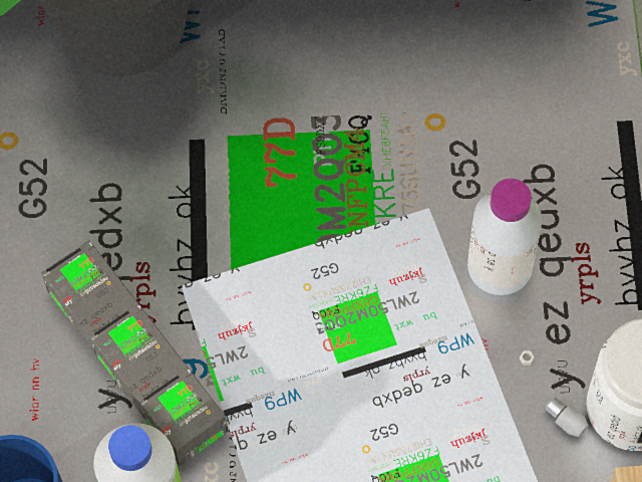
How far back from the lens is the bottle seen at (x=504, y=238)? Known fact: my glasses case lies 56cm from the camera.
The bottle seen at (x=504, y=238) has a depth from the camera of 156cm.

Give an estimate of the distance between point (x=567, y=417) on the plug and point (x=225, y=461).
The Euclidean distance from point (x=567, y=417) on the plug to point (x=225, y=461) measures 26cm.

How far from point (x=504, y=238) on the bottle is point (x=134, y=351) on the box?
As the crow flies, point (x=134, y=351) on the box to point (x=504, y=238) on the bottle is 30cm.

